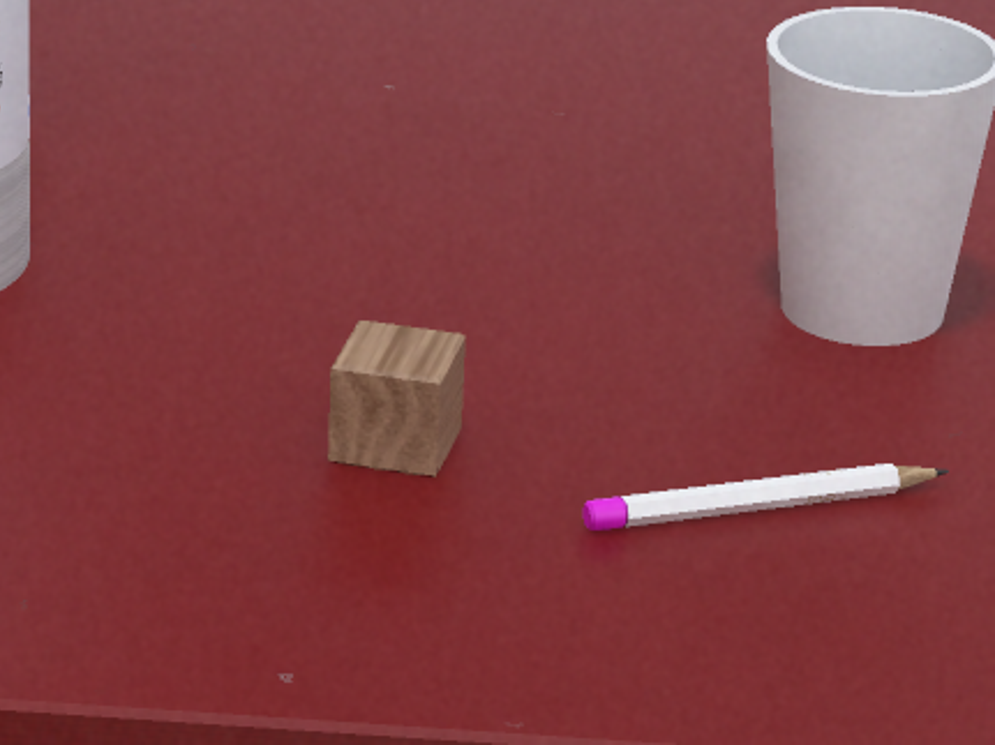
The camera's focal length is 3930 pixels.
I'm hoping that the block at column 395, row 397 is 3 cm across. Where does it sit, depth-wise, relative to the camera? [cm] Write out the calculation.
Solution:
Physical size ≈ 3.8 cm
Endpoints: (330, 389), (461, 407)
Size in the image = √((461 - 330)² + (407 - 389)²) = 132 px
Distance from the camera = focal length × physical size / size in the image = 3930 × 3.8 / 132 = 113.1 cm
